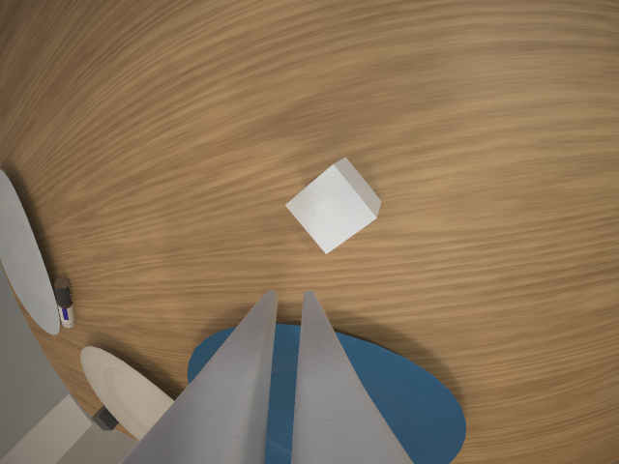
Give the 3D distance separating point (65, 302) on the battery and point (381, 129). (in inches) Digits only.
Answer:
14.5
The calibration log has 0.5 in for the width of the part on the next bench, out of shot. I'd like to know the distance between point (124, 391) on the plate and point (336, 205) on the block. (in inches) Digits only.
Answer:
15.7
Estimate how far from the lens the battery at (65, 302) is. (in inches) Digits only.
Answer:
10.5
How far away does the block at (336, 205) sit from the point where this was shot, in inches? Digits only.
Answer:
4.9
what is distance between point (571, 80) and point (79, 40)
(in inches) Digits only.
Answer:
13.2
